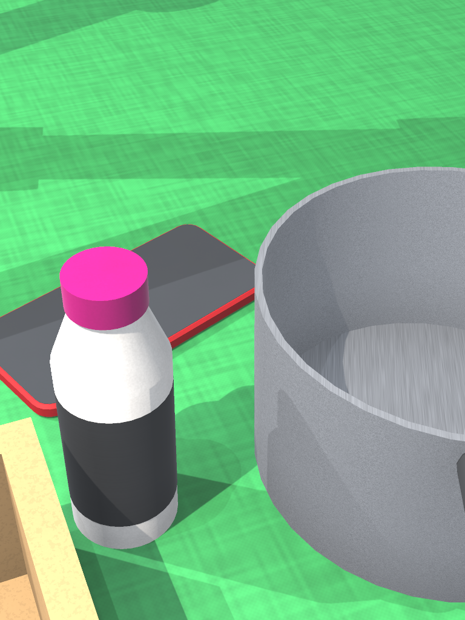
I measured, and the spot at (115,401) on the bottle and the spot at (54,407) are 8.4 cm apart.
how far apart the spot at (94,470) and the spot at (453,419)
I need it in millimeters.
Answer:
128 millimetres.
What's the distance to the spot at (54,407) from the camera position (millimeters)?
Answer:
325 millimetres.
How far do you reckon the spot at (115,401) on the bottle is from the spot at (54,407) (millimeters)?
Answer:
84 millimetres.
